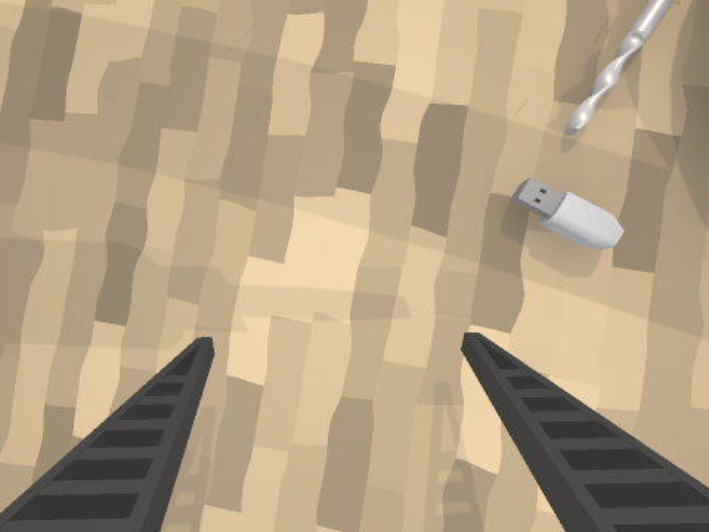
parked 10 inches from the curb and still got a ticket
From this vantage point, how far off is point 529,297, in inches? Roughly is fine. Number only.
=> 5
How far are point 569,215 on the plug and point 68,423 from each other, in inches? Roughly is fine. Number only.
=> 8
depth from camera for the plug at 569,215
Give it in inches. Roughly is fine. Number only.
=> 5
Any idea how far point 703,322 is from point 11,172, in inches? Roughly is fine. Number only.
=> 10
